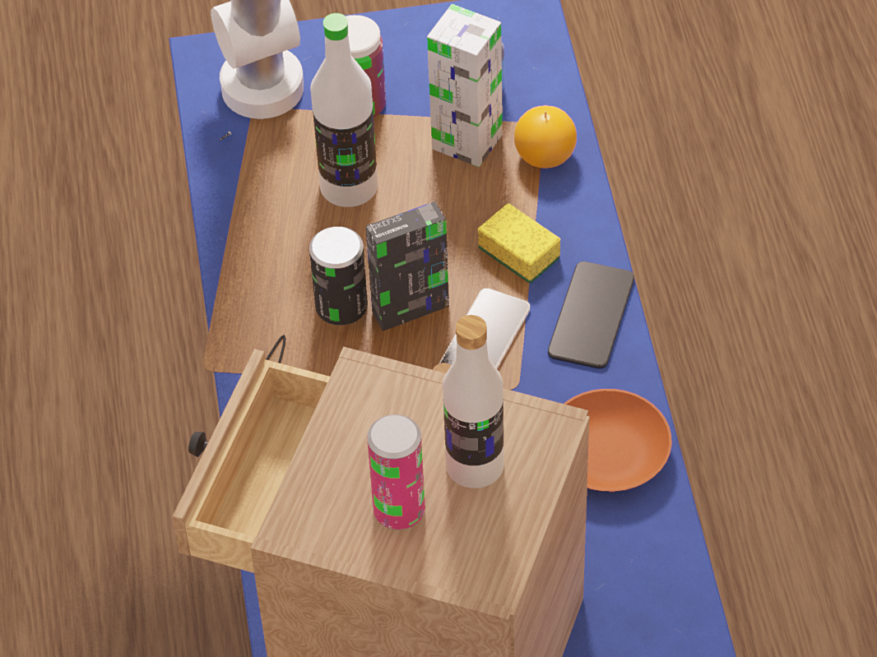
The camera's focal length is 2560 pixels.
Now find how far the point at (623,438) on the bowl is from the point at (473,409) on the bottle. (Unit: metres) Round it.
0.6 meters
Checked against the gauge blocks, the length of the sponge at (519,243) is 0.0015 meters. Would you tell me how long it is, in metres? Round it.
That 0.0015 meters doesn't fit this picture. I'd estimate 0.1 meters.
